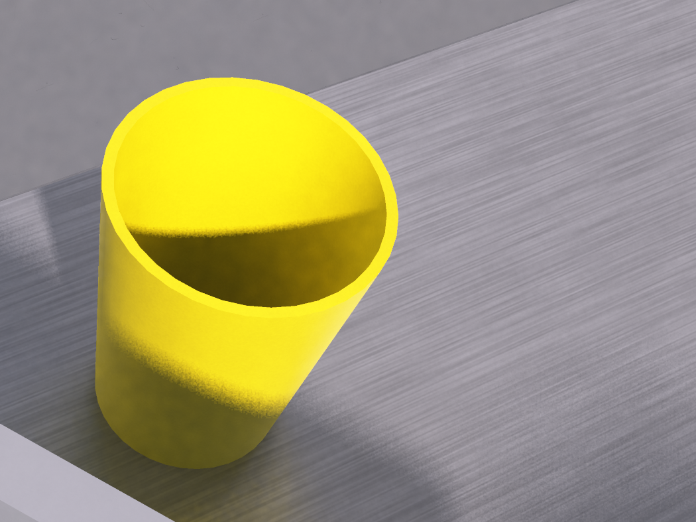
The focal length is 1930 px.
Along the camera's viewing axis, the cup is 531 mm out.
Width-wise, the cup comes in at 70 mm.
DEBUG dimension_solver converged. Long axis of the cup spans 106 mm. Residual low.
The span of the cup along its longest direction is 106 mm.
